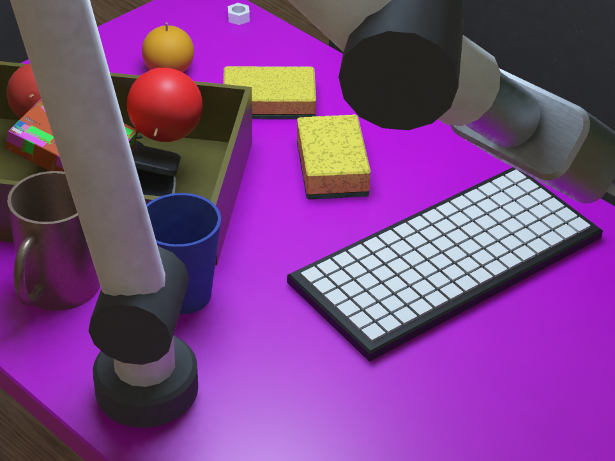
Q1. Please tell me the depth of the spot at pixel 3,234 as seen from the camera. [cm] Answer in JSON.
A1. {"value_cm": 139.3}

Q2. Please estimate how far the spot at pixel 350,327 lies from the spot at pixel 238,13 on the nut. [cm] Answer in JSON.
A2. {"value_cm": 55.3}

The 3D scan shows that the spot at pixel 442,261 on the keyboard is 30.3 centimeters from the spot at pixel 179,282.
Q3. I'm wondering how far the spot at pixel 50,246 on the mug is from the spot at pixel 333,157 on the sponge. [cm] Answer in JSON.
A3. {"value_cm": 33.1}

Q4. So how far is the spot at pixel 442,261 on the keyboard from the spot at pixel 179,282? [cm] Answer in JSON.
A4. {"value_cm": 30.3}

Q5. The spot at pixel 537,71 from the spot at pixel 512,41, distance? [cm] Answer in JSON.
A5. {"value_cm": 5.1}

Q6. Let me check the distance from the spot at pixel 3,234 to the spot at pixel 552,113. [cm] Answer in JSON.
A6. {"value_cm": 66.7}

